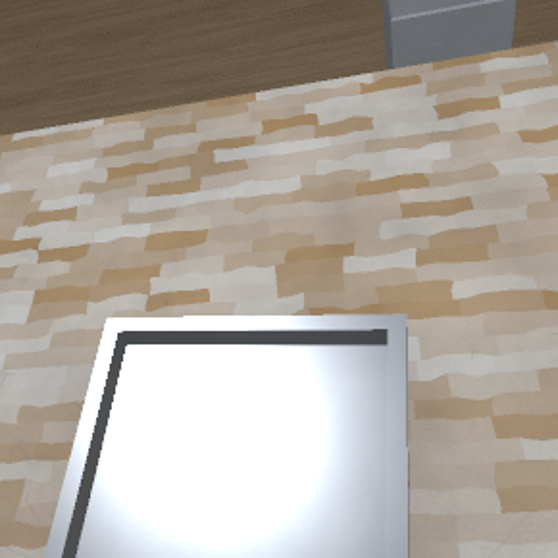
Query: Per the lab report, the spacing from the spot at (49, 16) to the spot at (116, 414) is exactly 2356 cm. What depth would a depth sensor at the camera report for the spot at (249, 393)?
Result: 306 mm
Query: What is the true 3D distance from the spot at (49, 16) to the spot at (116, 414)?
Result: That 2356 cm doesn't fit this picture. I'd estimate 2356 mm.
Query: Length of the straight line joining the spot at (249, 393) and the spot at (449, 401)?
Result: 79 mm
